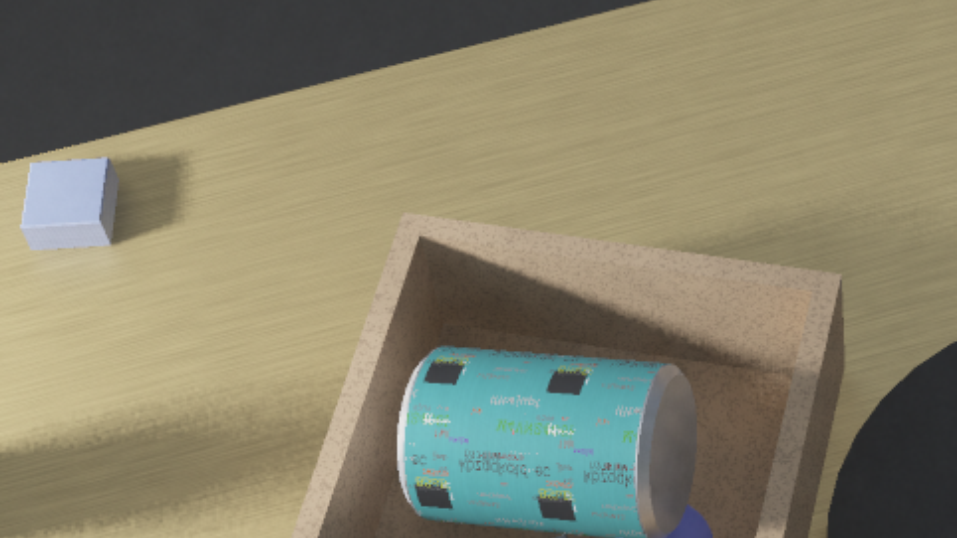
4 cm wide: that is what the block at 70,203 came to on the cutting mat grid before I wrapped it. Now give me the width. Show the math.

Physical size = 4.0 cm, as given
So the width is 4.0 cm.
